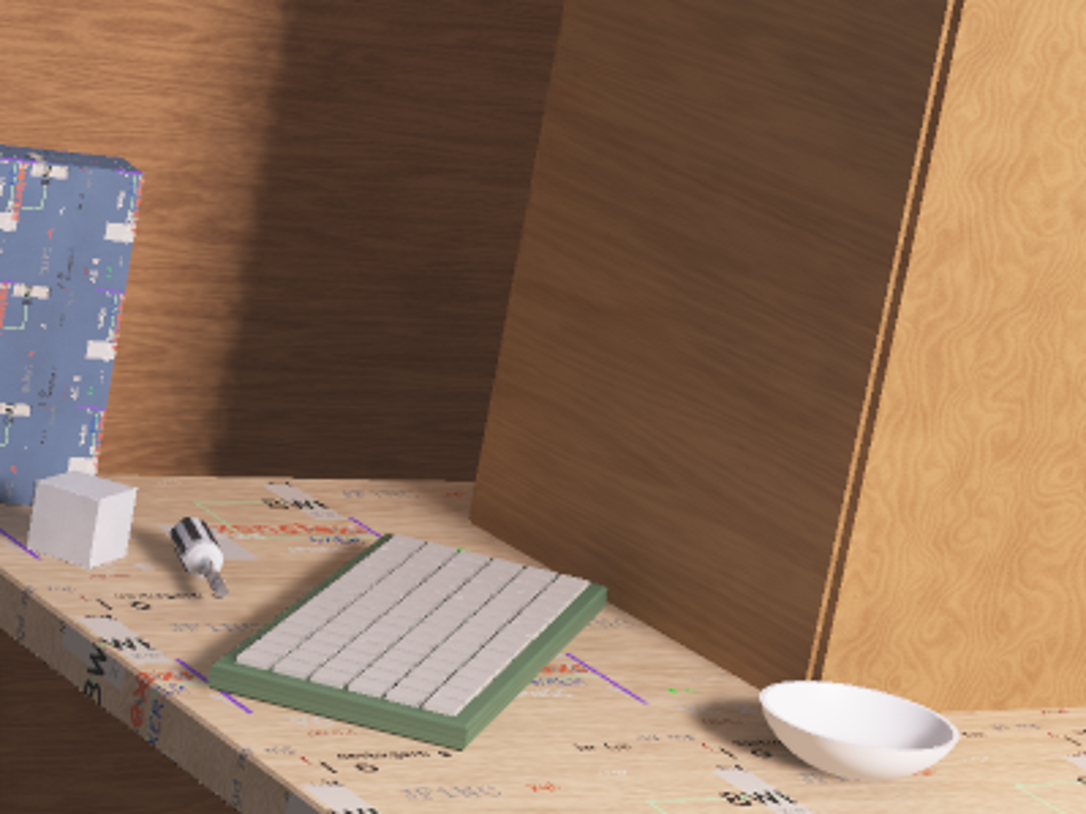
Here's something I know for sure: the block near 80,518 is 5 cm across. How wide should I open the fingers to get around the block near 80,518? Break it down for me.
Actual span = 5.0 cm (your figure)
There's nothing to calculate: the width is 5.0 cm.
